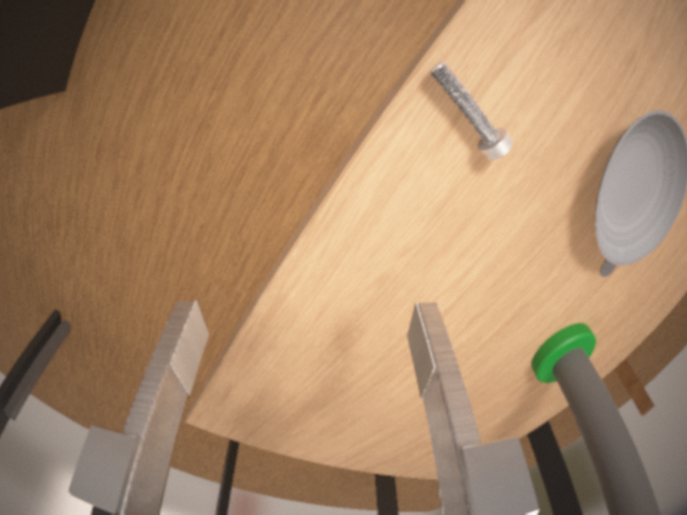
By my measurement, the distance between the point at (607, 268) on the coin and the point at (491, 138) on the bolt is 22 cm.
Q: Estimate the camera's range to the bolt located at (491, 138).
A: 17.7 cm
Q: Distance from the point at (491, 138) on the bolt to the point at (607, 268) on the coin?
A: 22 cm
